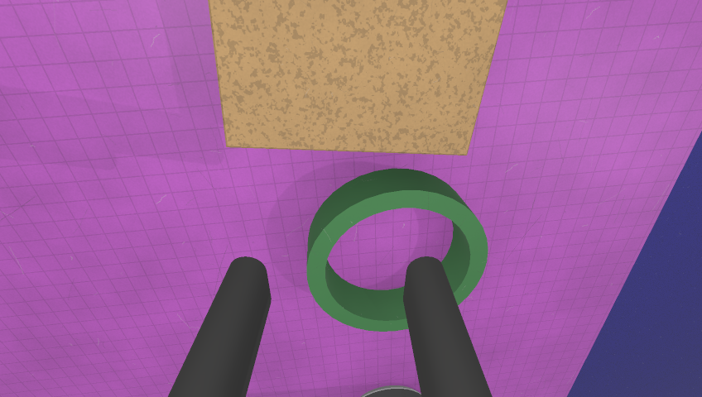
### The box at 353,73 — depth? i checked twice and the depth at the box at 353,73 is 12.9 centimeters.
12.9 centimeters

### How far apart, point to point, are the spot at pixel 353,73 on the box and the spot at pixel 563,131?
~13.3 centimeters

